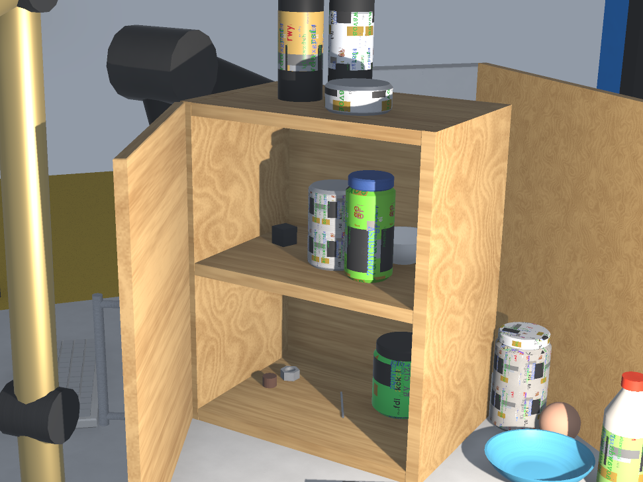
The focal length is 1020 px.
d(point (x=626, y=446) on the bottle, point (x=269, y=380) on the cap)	53.7 cm
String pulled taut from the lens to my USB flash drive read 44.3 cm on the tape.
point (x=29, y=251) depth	108 cm
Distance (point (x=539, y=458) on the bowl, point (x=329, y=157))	52.6 cm
